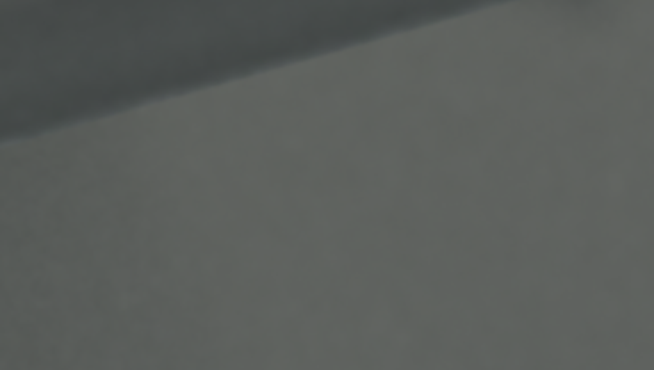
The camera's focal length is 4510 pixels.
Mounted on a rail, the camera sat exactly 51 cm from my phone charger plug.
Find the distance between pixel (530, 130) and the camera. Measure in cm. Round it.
Somewhere near 173 cm.

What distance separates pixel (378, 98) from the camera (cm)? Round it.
Approximately 173 cm.

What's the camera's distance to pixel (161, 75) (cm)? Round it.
109 cm from the camera.

